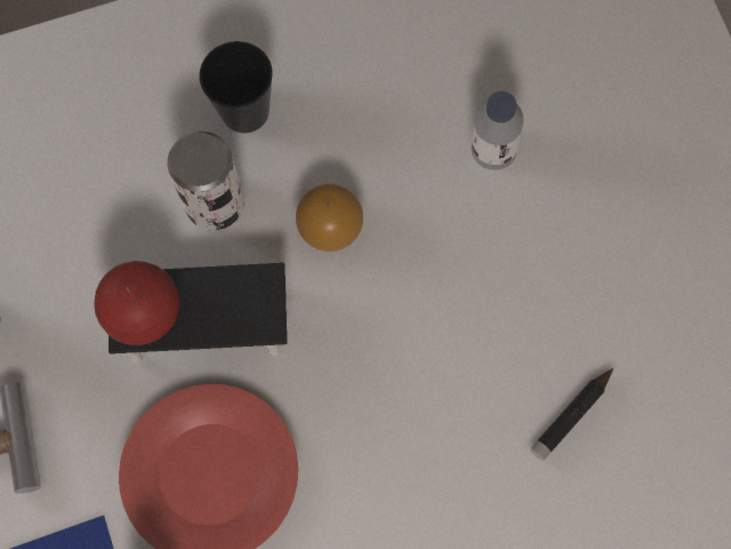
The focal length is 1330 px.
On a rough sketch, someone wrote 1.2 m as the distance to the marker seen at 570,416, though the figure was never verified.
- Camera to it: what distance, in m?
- 1.35 m
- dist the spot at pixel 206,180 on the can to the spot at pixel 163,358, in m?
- 0.2 m
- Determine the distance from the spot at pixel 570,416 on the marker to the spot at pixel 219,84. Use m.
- 0.52 m
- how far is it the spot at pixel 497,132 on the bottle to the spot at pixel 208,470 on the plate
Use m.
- 0.46 m
